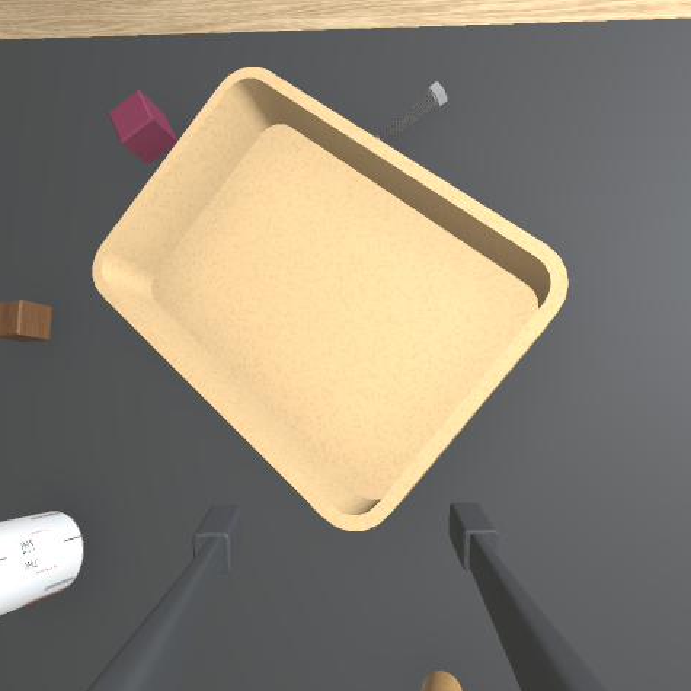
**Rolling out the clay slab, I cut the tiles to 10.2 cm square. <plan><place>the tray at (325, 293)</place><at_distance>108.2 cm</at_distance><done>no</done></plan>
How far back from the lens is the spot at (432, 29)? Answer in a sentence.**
It's roughly 28.9 cm from the lens.

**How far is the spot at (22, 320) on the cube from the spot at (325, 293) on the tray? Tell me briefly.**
Estimated: 22 cm.

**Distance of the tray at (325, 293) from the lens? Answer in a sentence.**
It's 27.7 cm away.

